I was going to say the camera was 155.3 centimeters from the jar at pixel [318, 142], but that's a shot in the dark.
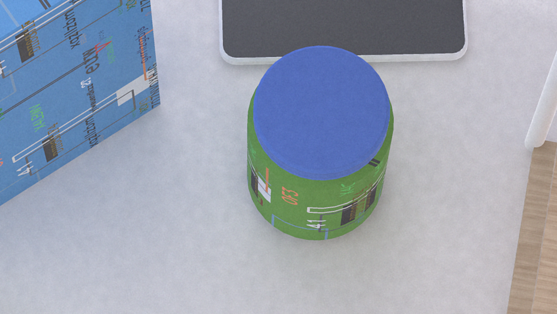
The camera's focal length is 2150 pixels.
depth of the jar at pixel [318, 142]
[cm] 116.5 centimeters
